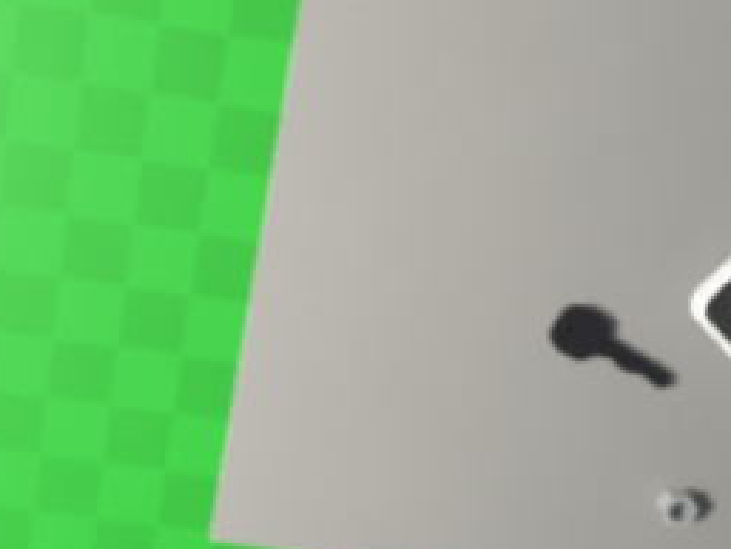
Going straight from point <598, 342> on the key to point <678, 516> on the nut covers 3.4 inches.
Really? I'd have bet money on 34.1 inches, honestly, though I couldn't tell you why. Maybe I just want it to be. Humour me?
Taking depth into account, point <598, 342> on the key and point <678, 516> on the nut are 3.4 inches apart.
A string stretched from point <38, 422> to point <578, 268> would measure 8.6 inches.
